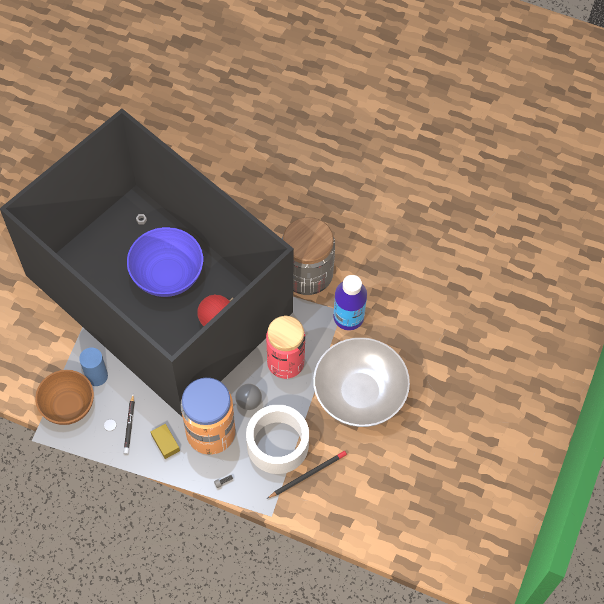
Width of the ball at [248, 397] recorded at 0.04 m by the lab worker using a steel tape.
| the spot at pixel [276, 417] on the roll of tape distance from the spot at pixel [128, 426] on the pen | 0.23 m. |
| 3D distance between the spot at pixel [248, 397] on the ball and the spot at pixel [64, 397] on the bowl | 0.29 m. |
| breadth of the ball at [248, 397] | 0.04 m. |
